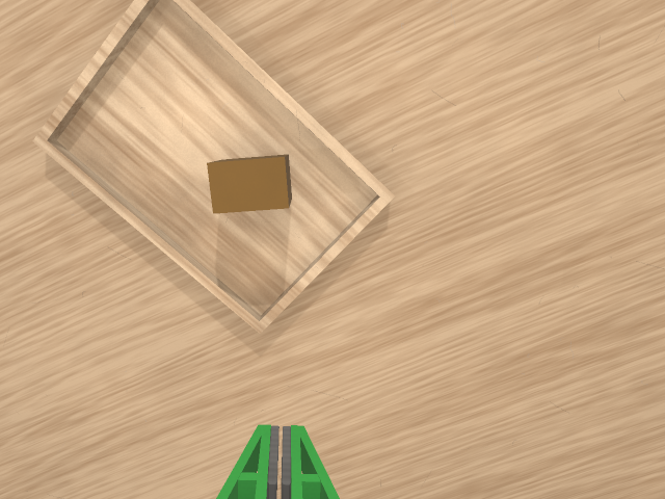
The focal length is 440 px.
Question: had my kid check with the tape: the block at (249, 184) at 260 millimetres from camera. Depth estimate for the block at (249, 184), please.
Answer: 260 millimetres.

